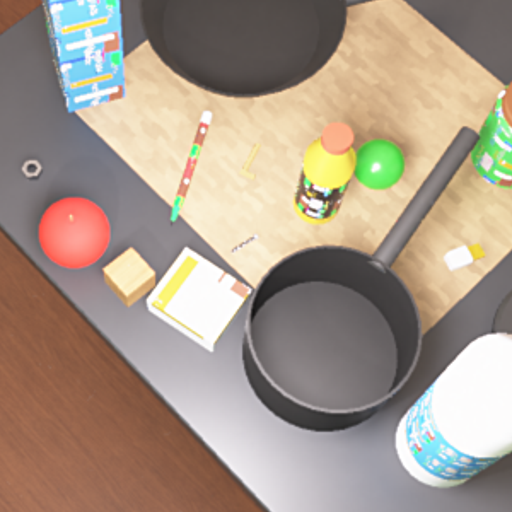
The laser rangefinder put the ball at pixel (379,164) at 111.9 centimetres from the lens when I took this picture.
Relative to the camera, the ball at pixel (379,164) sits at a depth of 111.9 centimetres.
